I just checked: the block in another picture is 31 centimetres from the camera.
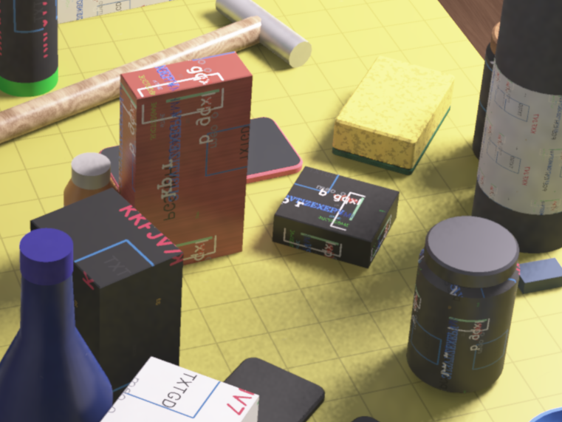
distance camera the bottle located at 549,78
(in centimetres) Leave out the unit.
153
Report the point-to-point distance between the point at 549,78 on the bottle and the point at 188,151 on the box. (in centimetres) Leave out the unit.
28
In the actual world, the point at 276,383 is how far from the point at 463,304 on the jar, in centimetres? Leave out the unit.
15
